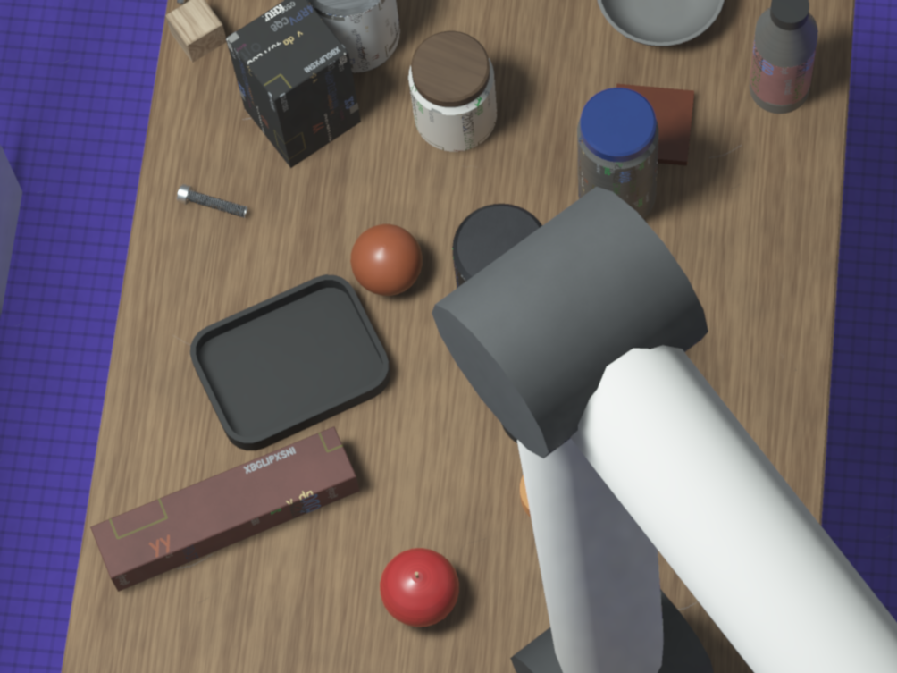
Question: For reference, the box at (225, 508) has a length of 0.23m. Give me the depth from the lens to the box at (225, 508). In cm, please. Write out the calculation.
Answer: True size ~ 23.0 cm (your figure)
Edge pixels: (102, 559), (347, 458)
Size in pixels = sqrt((347 - 102)**2 + (559 - 458)**2) = 265 px
Focal length ~ 2900 px
Distance = focal length * true size / size in pixels = 2900 * 23.0 / 265 = 251.7 cm
